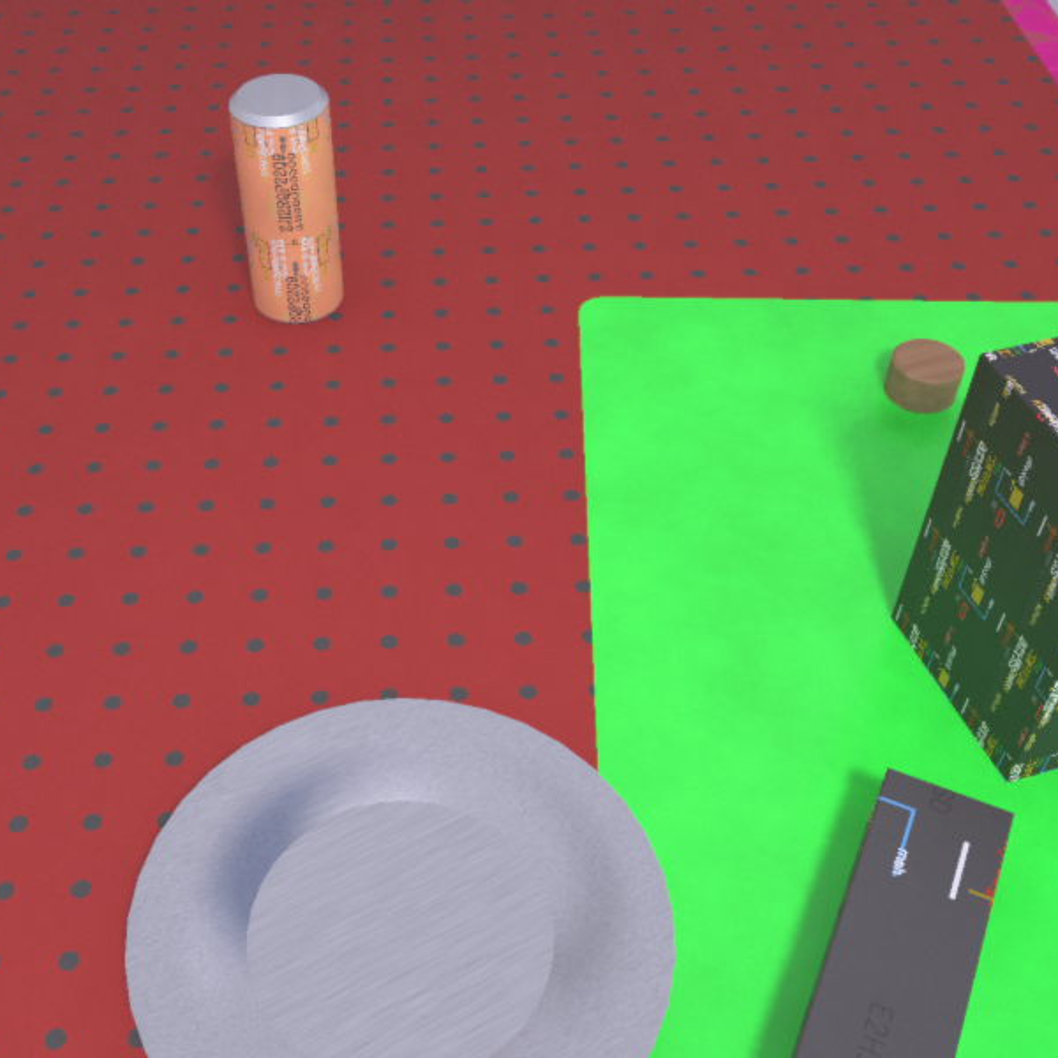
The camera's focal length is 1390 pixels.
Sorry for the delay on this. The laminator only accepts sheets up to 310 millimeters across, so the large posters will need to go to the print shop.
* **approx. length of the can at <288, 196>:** 139 millimeters
